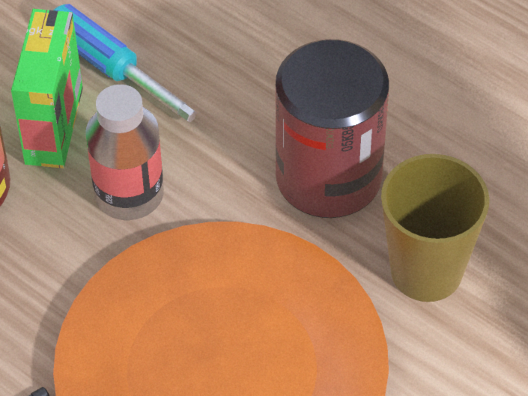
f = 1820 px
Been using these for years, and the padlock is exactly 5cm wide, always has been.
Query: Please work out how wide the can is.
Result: 7.2cm
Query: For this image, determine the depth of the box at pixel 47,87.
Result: 120.6cm
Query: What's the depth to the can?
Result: 116.3cm
